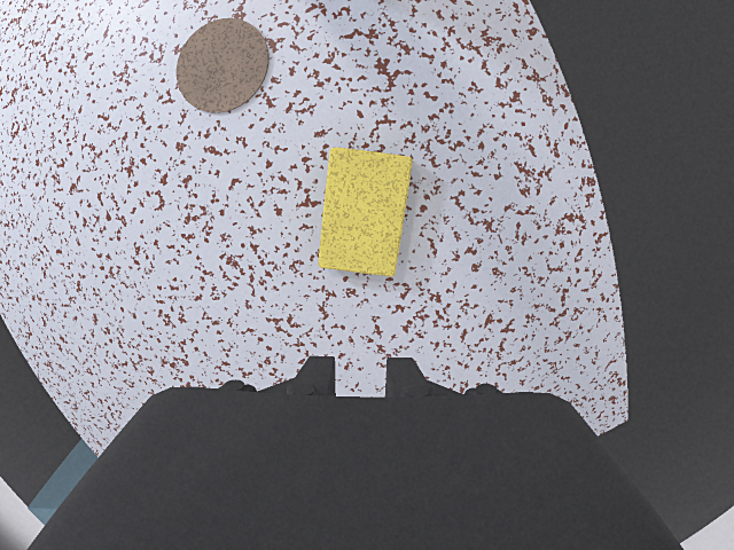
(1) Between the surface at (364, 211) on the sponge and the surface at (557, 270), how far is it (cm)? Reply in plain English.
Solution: As the crow flies, the surface at (364, 211) on the sponge to the surface at (557, 270) is 21.5 cm.
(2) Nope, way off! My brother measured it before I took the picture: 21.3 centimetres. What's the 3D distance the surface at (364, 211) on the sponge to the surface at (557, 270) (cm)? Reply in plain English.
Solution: The distance from the surface at (364, 211) on the sponge to the surface at (557, 270) is 21.3 cm.
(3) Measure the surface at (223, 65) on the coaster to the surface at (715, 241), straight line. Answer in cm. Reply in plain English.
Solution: As the crow flies, the surface at (223, 65) on the coaster to the surface at (715, 241) is 205.2 cm.
